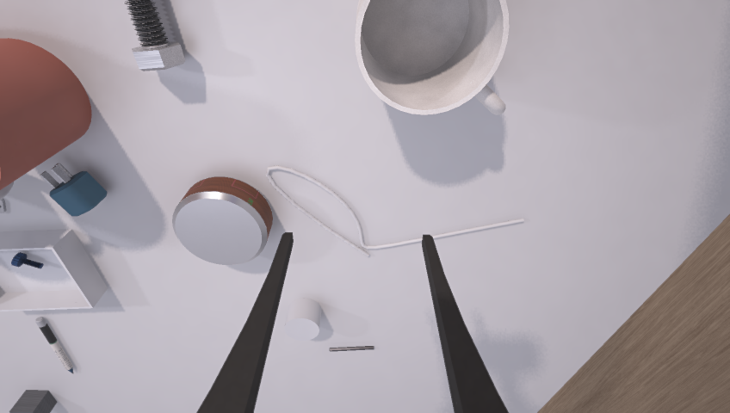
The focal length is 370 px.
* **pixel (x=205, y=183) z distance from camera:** 13.1 inches
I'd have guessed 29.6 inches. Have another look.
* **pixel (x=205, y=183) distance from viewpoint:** 13.1 inches
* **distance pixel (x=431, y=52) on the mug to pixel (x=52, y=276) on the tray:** 18.1 inches
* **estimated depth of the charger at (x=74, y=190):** 12.7 inches
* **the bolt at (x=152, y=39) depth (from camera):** 10.3 inches
